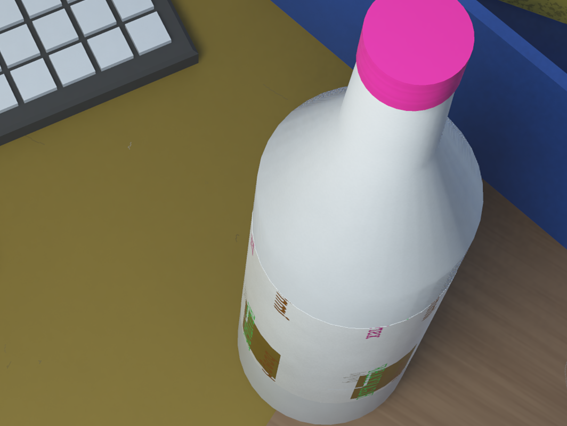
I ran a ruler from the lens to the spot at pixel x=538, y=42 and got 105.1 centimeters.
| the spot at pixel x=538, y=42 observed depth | 105.1 centimeters |
